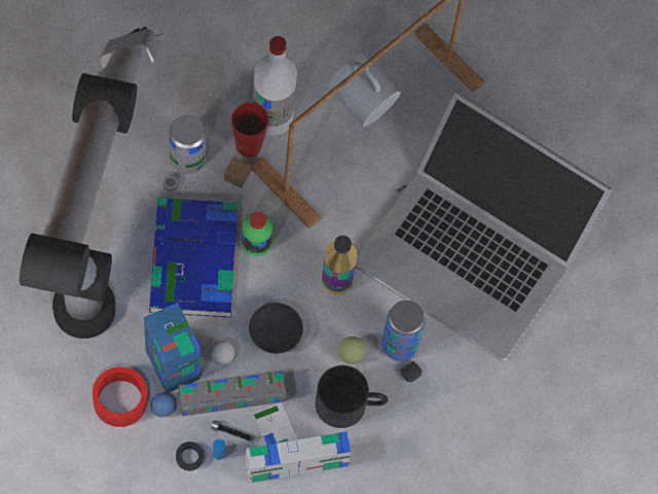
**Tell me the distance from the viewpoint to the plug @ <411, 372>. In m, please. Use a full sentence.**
The plug @ <411, 372> is at a depth of 4.3 m.

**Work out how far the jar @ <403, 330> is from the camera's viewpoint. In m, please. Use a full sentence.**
Along the camera's viewing axis, the jar @ <403, 330> is 4.2 m out.

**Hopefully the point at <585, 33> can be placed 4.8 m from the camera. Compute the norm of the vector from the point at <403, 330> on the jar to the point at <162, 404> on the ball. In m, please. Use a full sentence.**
The 3D distance between the point at <403, 330> on the jar and the point at <162, 404> on the ball comes to 0.4 m.

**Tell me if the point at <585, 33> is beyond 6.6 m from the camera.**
No

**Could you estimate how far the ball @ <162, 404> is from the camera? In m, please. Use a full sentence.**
The camera is separated from the ball @ <162, 404> by 4.2 m.

